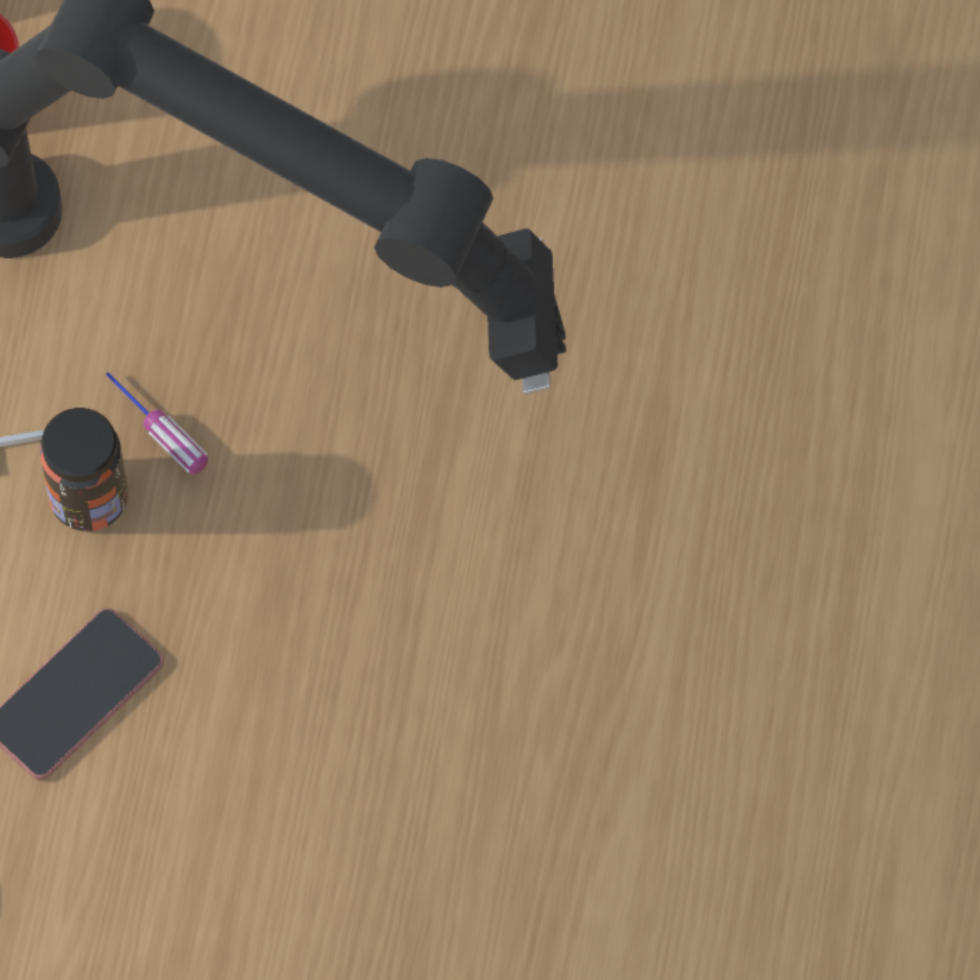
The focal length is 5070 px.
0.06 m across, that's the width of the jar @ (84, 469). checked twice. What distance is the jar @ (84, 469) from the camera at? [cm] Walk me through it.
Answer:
Real span ≈ 6.0 cm (as stated)
Edges: (45, 475), (123, 462)
Span in the image = √((123 − 45)² + (475 − 462)²) = 79 px
Distance from the camera = focal length × real span / span in the image = 5070 × 6.0 / 79 = 385.1 cm
